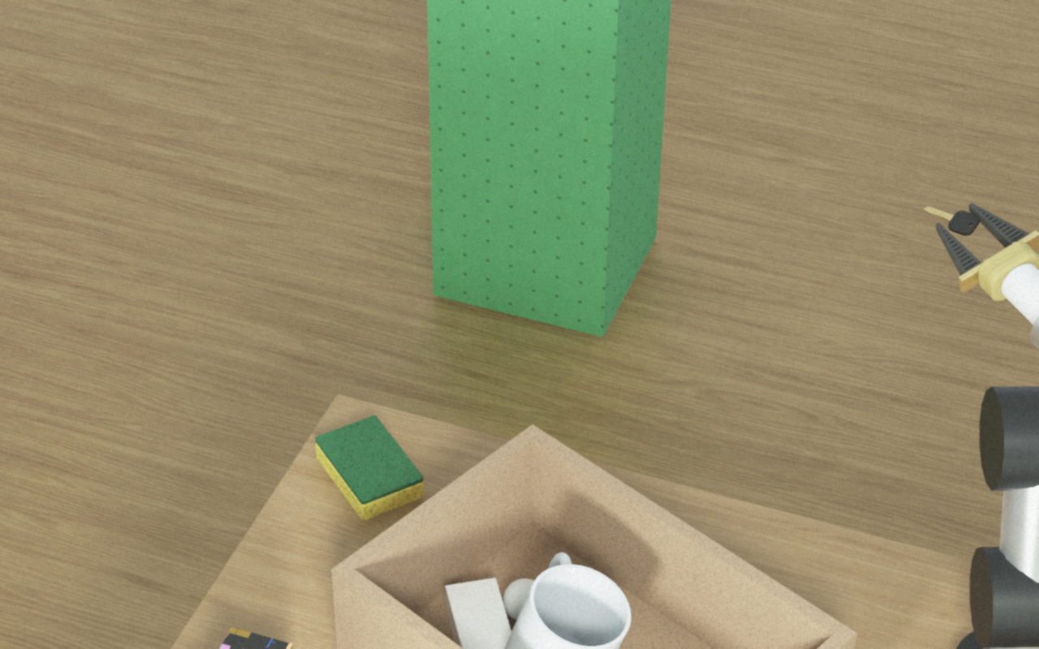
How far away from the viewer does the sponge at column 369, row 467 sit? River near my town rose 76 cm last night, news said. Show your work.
Physical span ≈ 7.4 cm
Endpoints: (339, 488), (398, 445)
Span in pixels = √((398 - 339)² + (488 - 445)²) = 73 px
Focal length ≈ 2180 px
Distance from the camera = focal length × physical span / span in pixels = 2180 × 7.4 / 73 = 221.0 cm
